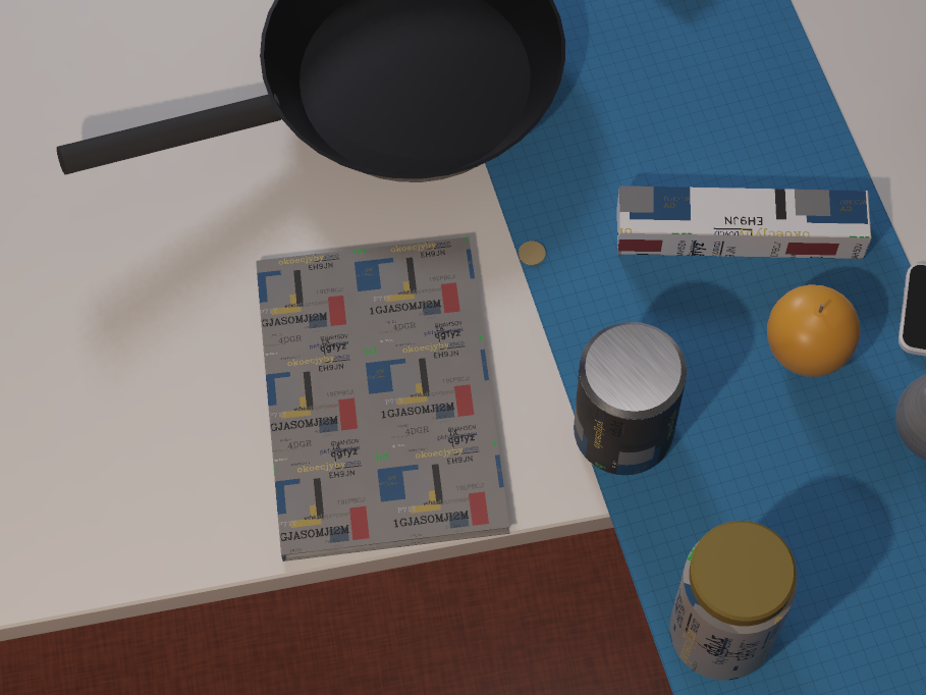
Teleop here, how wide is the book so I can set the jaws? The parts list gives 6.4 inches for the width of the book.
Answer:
The answer is 6.4 inches.
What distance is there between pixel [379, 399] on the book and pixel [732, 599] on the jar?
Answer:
13 inches
